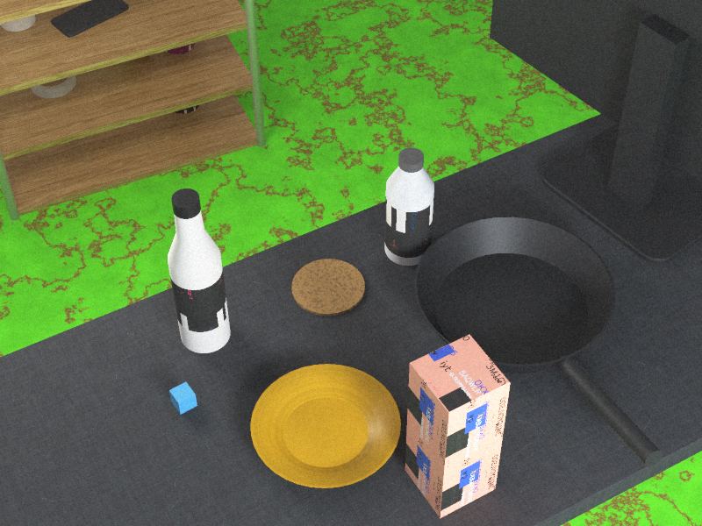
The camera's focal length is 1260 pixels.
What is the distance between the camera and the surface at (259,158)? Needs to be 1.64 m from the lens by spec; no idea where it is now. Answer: Depth: 2.79 m.
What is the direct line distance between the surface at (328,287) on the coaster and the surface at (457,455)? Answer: That's roughly 0.36 m.
